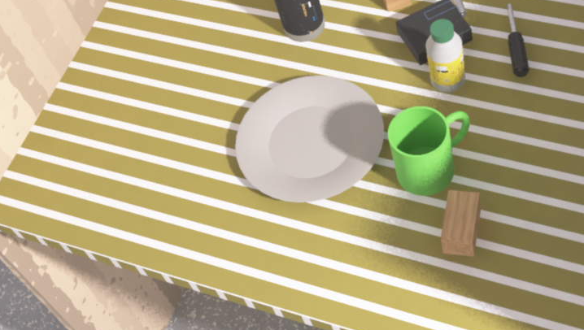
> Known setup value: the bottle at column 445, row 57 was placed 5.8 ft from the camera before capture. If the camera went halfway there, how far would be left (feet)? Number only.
2.9
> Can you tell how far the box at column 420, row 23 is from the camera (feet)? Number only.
6.2
